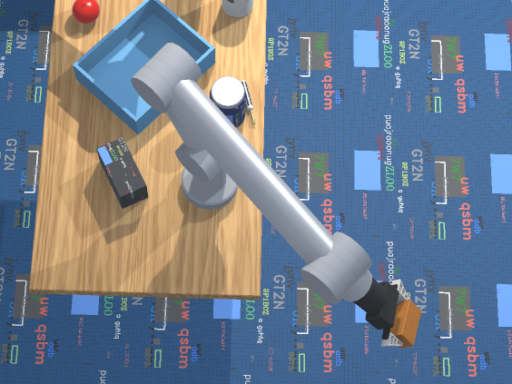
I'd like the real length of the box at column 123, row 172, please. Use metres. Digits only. 0.14
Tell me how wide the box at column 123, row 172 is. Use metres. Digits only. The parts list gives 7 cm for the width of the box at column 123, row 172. 0.07
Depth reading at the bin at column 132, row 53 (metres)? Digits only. 3.24
